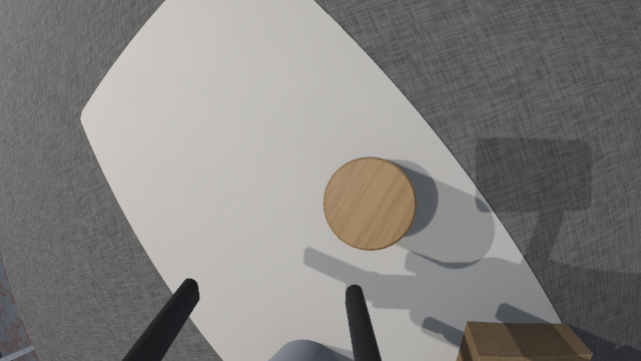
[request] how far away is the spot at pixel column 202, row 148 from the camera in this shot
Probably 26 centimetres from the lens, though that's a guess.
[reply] approx. 23.1 centimetres
